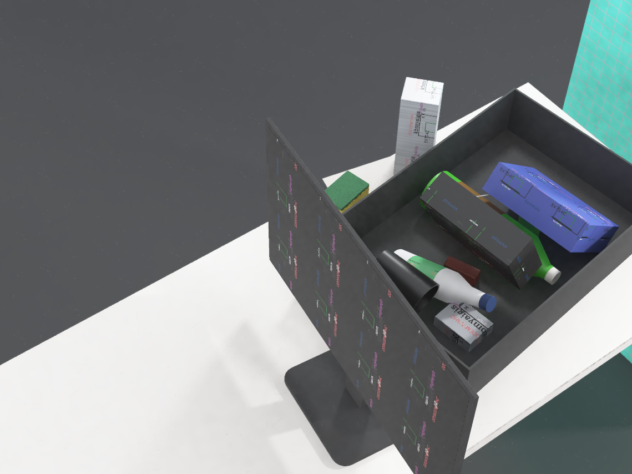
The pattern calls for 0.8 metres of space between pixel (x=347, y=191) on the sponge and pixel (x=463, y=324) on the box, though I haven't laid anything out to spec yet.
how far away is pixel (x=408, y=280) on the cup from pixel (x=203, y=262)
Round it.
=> approximately 0.4 metres
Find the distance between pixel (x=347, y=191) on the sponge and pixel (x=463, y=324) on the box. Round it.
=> approximately 0.4 metres
